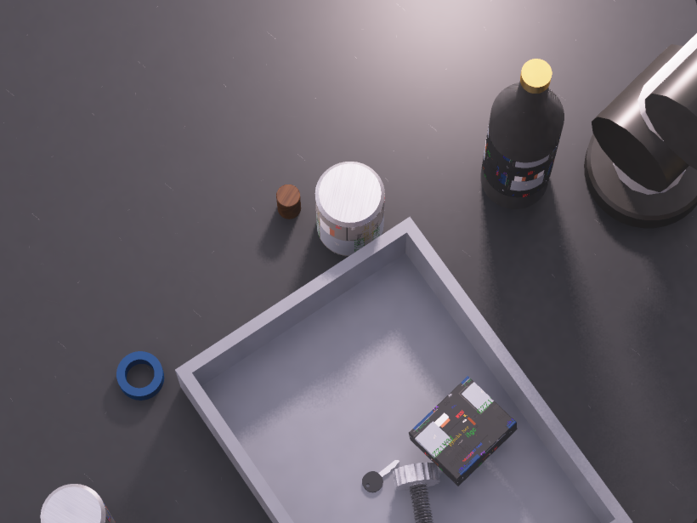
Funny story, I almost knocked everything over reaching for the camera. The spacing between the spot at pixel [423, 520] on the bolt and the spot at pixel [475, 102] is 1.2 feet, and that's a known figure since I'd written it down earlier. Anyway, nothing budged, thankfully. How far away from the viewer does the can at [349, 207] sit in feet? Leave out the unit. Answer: 5.5
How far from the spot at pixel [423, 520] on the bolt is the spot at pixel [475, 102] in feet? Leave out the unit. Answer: 1.2
